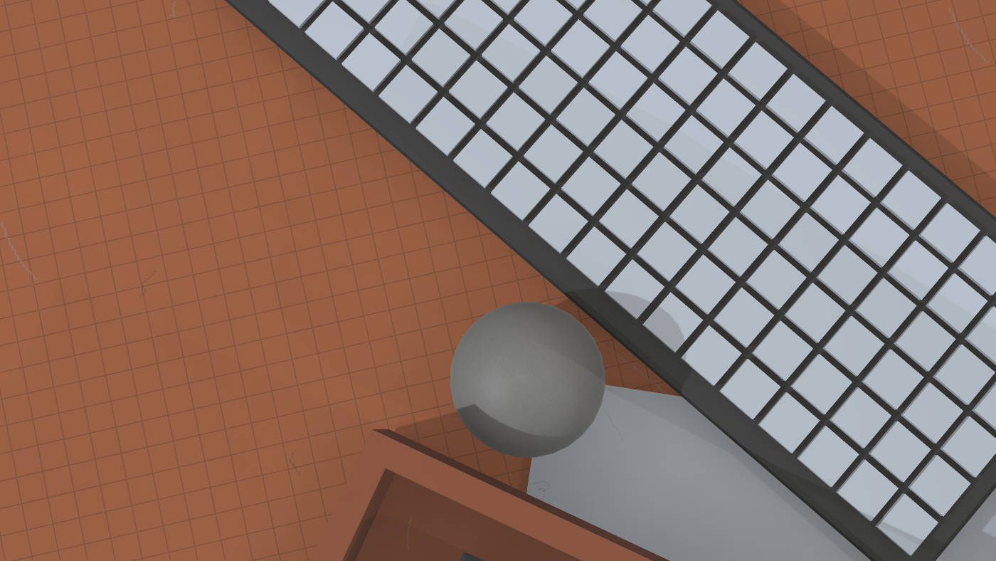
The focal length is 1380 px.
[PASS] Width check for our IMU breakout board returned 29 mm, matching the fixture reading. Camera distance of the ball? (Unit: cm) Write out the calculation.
Physical size ≈ 5.5 cm
Endpoints: (450, 379), (605, 379)
Size in the image = 605 - 450 = 155 px
Distance from the camera = focal length * physical size / size in the image = 1380 * 5.5 / 155 = 49.0 cm
